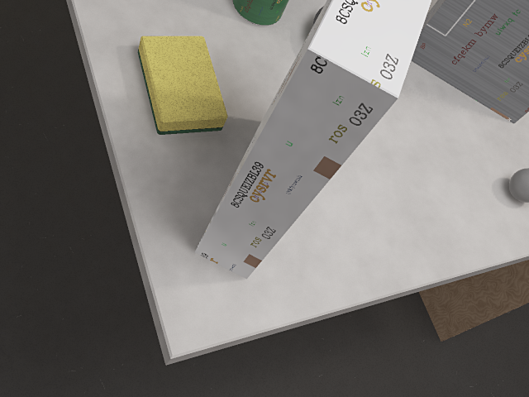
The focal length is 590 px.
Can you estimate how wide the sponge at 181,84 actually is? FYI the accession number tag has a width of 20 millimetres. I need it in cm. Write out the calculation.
Depth ≈ 64.0 cm
Edges: (147, 91), (215, 75)
Size in the image = √((215 - 147)² + (91 - 75)²) = 70 px
Physical size = depth · size in the image / focal length = 64.0 · 70 / 590 = 7.6 cm
